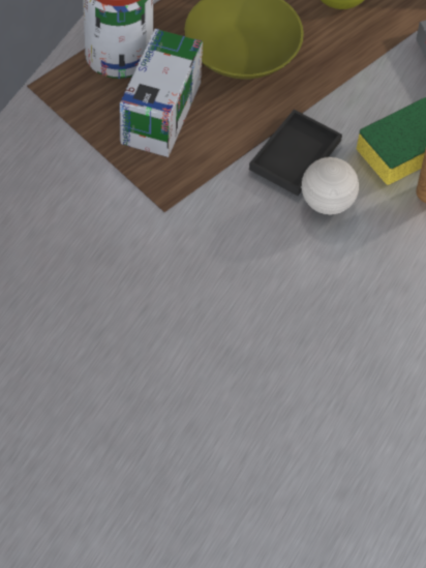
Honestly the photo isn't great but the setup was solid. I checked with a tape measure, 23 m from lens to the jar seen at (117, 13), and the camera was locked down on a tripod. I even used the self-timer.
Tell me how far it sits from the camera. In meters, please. About 1.82 m, going by the photo. Is 23 m a typo?
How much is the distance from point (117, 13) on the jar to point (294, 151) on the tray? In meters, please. Around 0.27 m.
